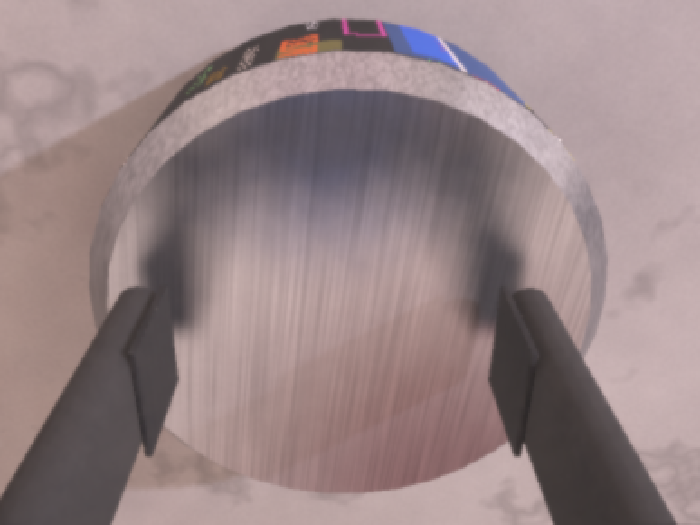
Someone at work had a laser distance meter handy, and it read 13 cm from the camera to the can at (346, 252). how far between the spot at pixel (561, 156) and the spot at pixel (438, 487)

14 cm

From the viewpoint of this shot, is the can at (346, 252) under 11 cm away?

nope

